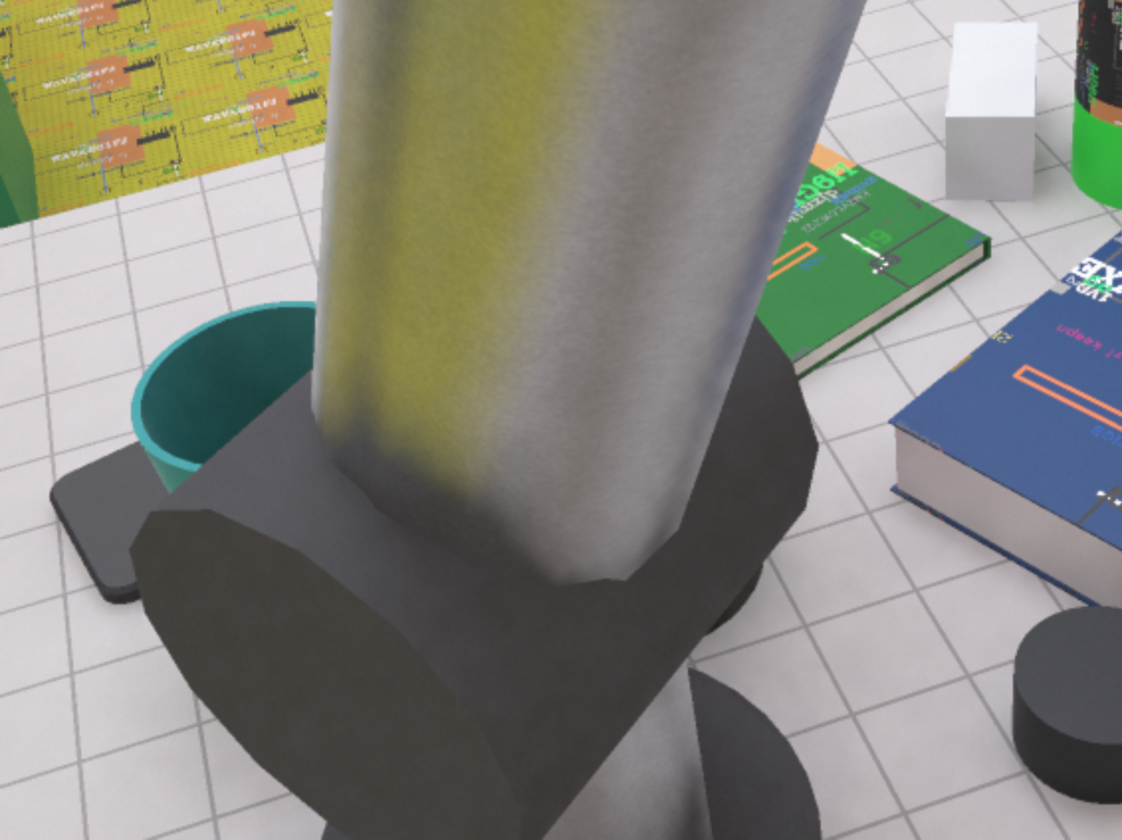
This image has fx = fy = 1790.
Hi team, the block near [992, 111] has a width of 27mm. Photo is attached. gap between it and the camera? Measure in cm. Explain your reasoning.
Real size ≈ 2.7 cm (from the question)
Opposite edges: (946, 109), (1035, 112)
Size in pixels = √((1035 − 946)² + (112 − 109)²) = 89 px
Depth = focal length × real size ÷ size in pixels = 1790 × 2.7 ÷ 89 = 54.3 cm
